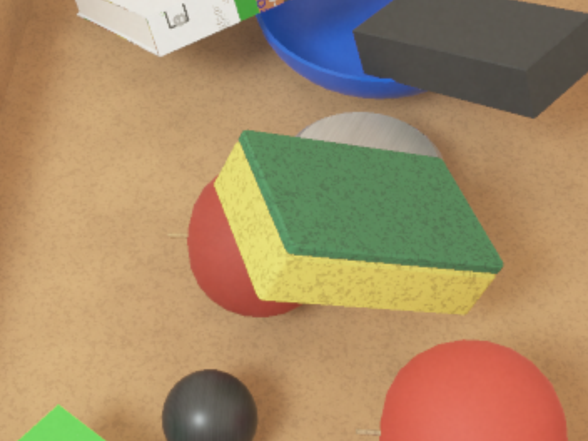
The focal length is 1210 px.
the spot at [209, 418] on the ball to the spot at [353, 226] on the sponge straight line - 103 mm
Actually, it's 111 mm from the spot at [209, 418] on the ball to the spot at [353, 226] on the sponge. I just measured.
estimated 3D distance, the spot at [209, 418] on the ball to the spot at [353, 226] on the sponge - 111 mm
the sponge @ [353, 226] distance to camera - 549 mm
